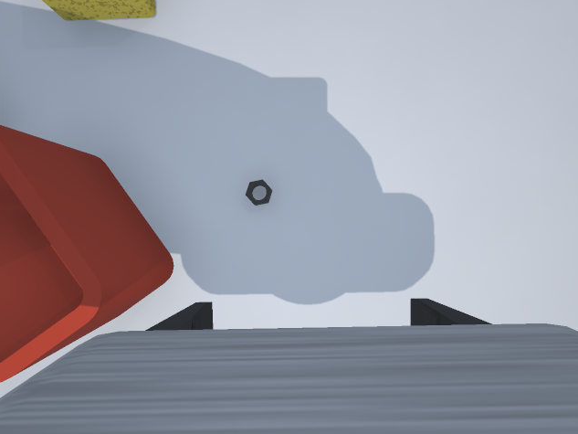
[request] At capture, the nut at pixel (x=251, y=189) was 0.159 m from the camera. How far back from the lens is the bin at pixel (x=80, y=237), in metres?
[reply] That's 0.108 m.
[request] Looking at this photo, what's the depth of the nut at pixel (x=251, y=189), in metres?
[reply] That's given as 0.159 m.
